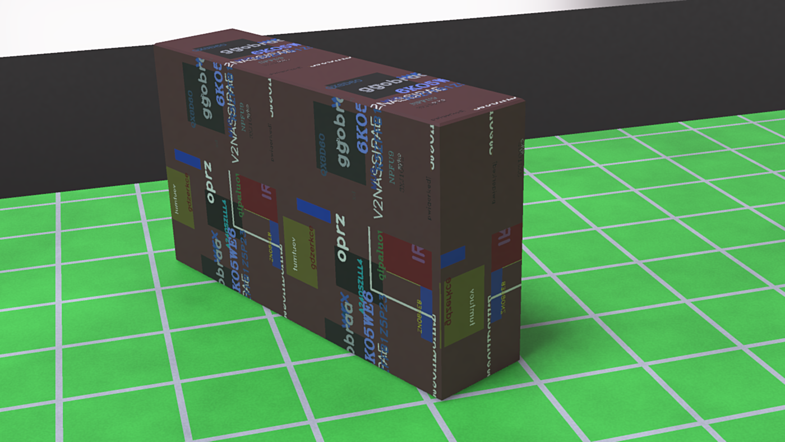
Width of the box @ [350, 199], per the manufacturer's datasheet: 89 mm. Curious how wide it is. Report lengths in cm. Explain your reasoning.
True size = 8.9 cm (given)
There's nothing to calculate: the width is 8.9 cm.
